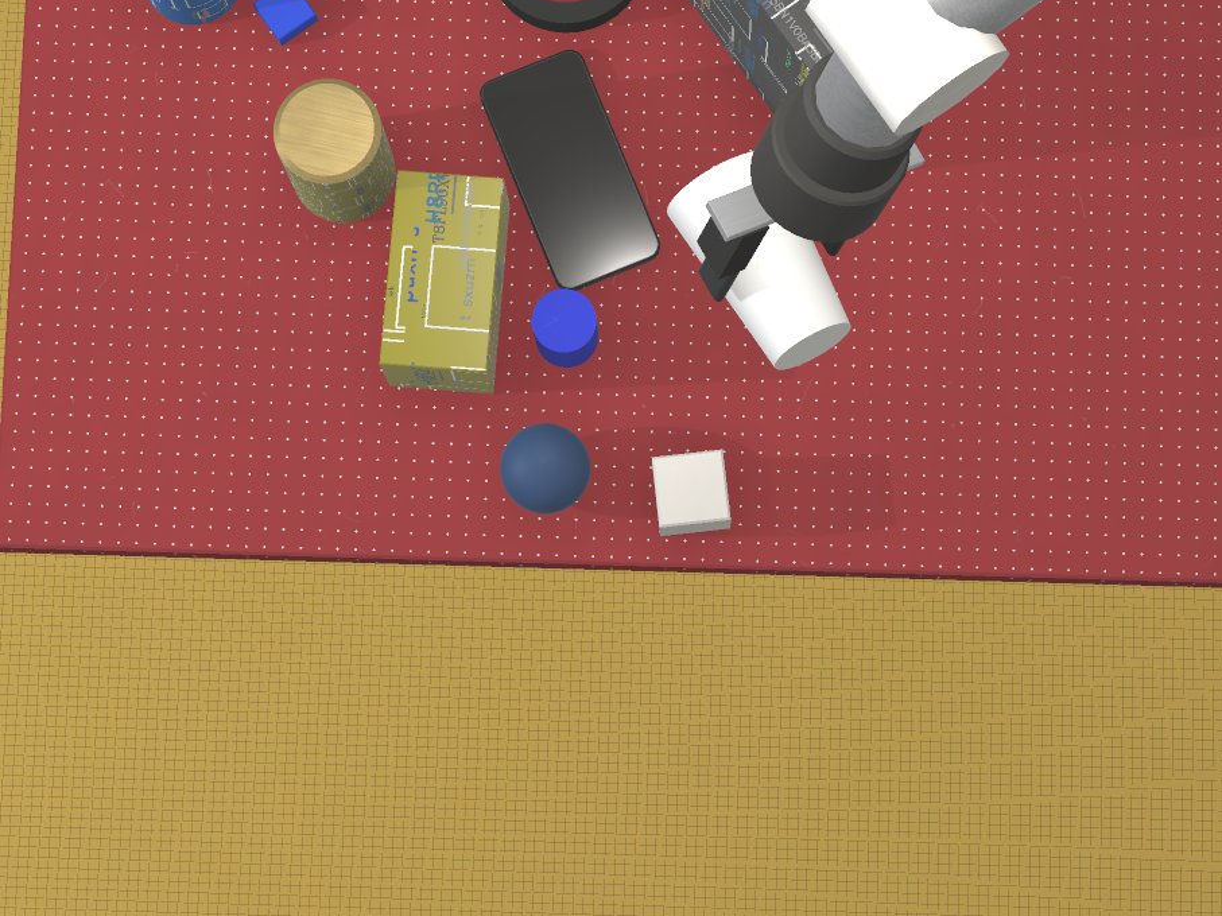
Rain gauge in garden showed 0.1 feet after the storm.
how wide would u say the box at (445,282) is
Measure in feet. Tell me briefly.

Roughly 0.2 feet.

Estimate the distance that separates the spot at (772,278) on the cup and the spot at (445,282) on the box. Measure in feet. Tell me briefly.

It's about 1.2 feet.

